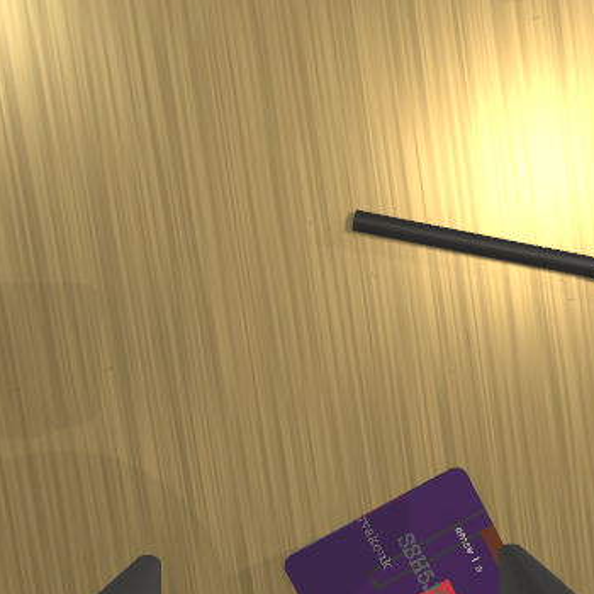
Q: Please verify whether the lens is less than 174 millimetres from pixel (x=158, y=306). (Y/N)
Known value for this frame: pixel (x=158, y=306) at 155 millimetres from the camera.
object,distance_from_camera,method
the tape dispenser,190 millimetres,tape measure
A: Y
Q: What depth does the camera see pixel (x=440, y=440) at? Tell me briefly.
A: The depth is 154 millimetres.
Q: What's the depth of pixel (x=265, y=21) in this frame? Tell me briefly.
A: That's 147 millimetres.
